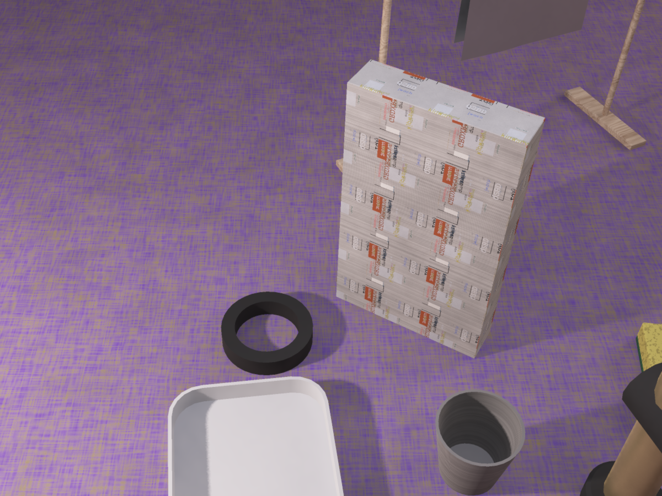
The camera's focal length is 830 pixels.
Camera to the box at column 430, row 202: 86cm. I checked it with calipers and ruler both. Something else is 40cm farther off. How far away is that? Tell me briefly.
That would be 126cm.
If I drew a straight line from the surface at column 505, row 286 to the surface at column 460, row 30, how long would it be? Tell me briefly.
Straight line: 33.4cm.
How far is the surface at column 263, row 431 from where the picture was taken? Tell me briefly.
89.9cm.
